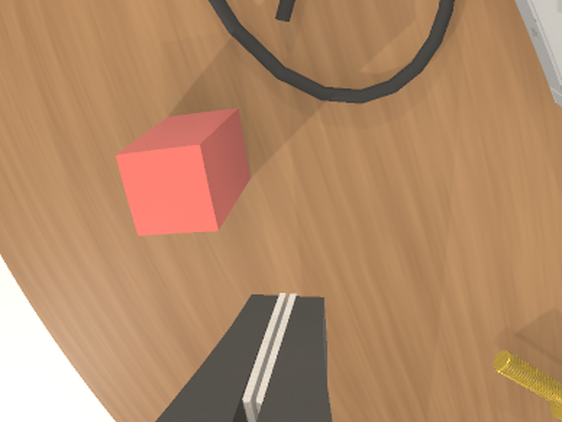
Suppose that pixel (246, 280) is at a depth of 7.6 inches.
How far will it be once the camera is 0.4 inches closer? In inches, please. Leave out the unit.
7.2
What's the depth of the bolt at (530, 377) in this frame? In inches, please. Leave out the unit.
6.9
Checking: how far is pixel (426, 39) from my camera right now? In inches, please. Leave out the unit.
5.5
